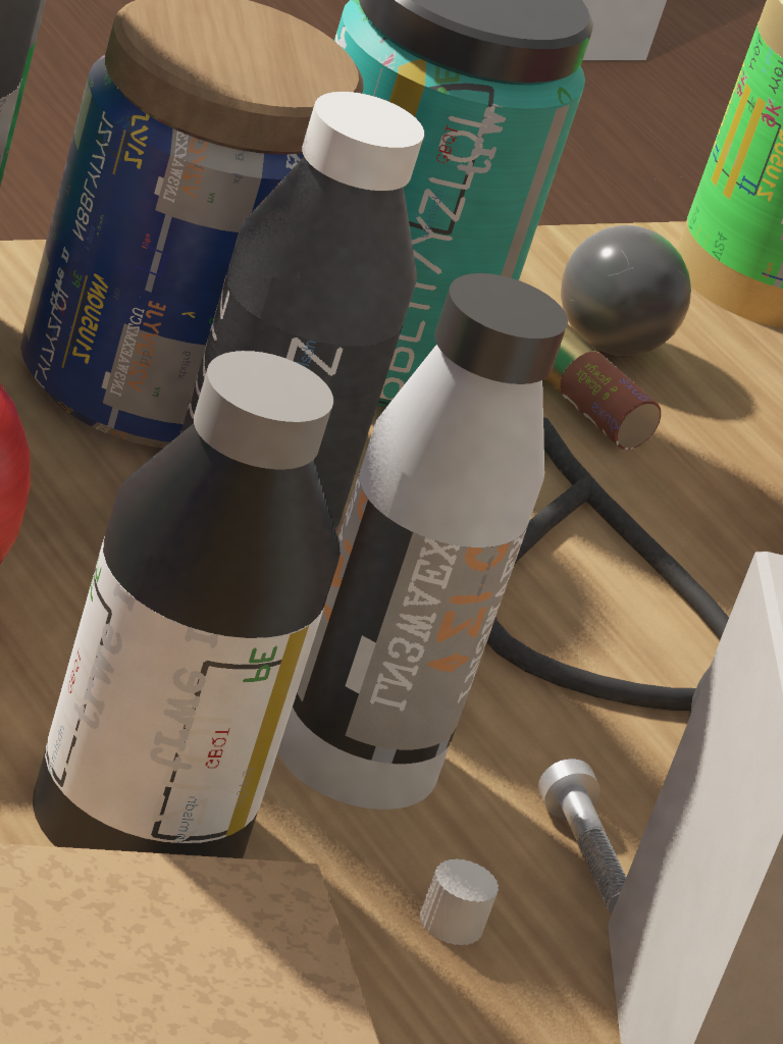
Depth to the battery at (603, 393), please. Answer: 1083 mm
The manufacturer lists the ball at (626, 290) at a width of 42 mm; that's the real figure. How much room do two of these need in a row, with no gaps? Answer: 84 mm
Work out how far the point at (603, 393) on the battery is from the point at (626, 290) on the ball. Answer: 45 mm
